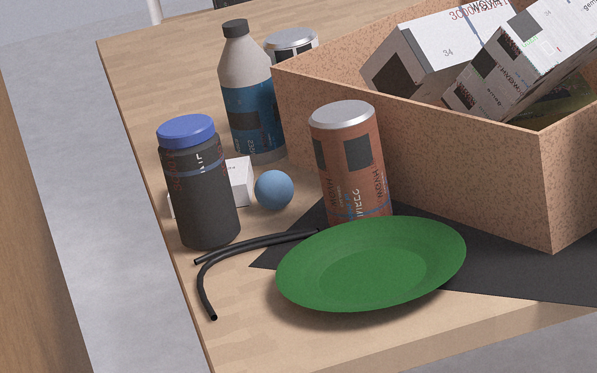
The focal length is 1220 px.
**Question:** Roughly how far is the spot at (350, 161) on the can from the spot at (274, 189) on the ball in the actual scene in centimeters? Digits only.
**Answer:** 13

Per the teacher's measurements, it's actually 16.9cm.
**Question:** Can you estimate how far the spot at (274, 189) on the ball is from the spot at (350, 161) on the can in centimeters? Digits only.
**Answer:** 16.9

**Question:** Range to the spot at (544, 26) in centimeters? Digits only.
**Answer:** 143.2

